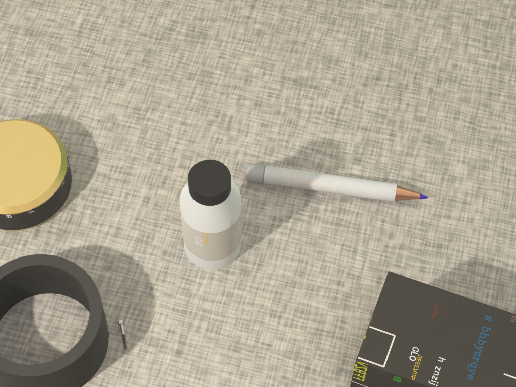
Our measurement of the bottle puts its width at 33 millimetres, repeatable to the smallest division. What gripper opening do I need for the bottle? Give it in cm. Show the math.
Real span = 3.3 cm (given)
So the width is 3.3 cm.
